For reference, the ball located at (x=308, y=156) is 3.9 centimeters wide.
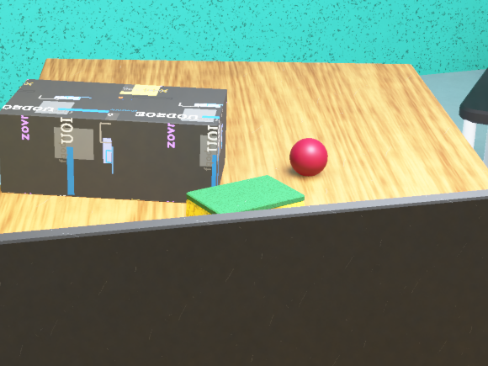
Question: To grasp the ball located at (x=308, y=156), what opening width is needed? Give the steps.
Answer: True size = 3.9 cm (as stated)
So the width is 3.9 cm.
